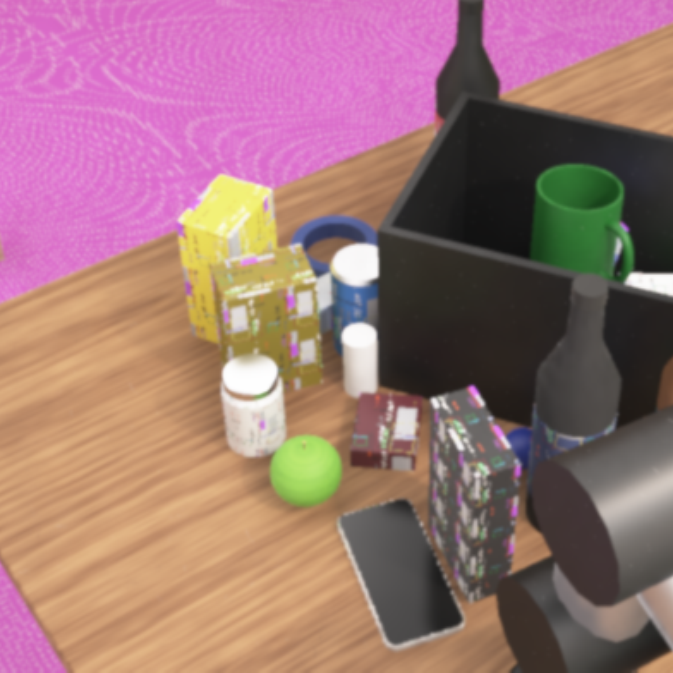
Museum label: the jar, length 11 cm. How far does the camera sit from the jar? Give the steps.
True span = 11.0 cm (given)
Edges: (249, 354), (257, 455)
Span in the image = √((257 - 249)² + (455 - 354)²) = 101 px
Focal length ≈ 1380 px
Depth = focal length × true span / span in the image = 1380 × 11.0 / 101 = 150.3 cm
